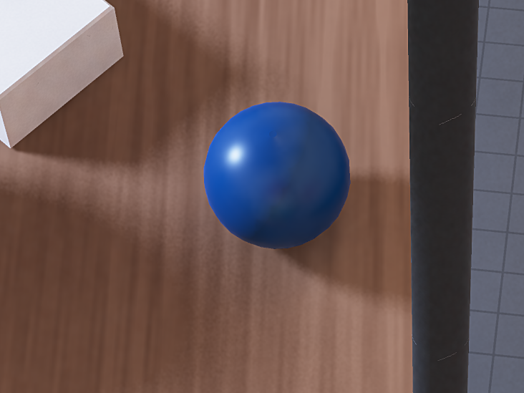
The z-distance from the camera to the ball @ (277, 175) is 637 millimeters.
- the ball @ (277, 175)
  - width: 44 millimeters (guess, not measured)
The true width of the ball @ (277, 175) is 42 millimeters.
